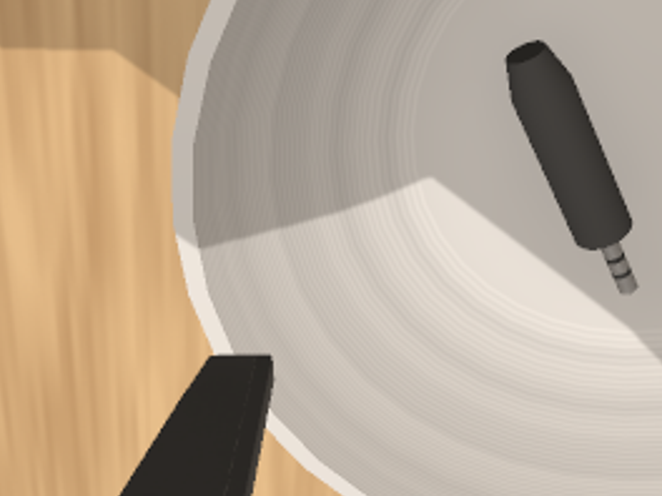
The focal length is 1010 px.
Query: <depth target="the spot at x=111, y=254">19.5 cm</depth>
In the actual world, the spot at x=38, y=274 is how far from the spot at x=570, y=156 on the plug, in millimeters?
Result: roughly 104 mm
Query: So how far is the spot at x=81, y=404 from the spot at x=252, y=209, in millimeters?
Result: roughly 81 mm
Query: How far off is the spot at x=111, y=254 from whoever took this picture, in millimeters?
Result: 195 mm
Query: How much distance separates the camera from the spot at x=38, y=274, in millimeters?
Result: roughly 199 mm
